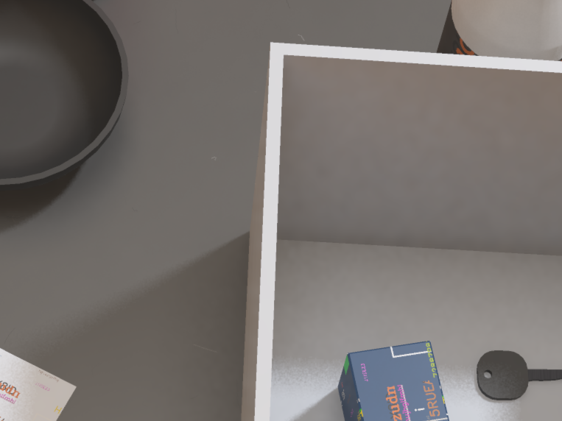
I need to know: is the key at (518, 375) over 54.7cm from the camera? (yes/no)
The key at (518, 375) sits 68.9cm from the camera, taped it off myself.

yes

